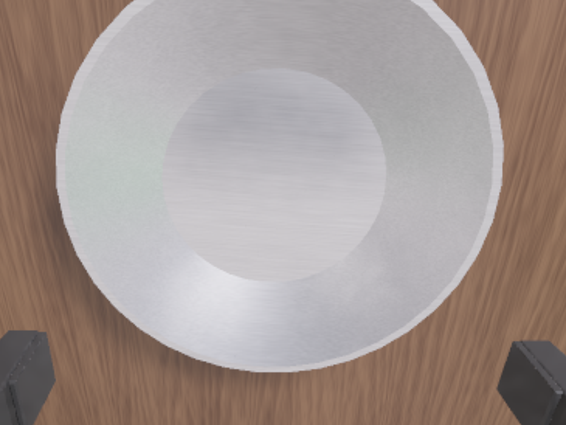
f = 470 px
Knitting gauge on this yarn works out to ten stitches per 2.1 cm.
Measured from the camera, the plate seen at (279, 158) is 17.4 cm away.
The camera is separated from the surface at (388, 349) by 21.4 cm.
